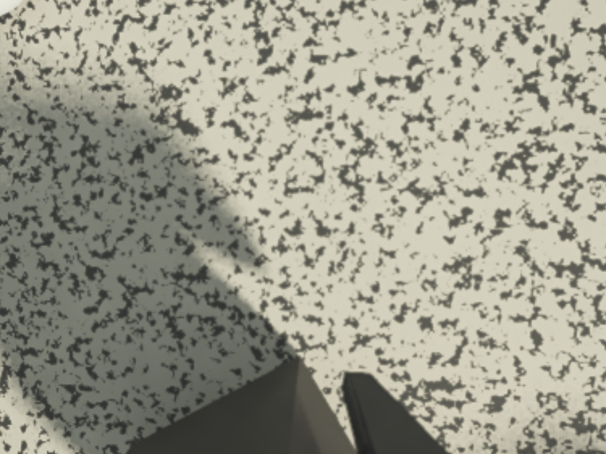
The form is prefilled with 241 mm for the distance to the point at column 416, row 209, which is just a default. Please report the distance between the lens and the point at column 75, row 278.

Maybe 117 mm.

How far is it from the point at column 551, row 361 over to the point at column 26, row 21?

My estimate is 147 mm.

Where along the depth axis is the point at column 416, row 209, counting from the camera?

Somewhere near 114 mm.

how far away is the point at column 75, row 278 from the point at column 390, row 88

~88 mm

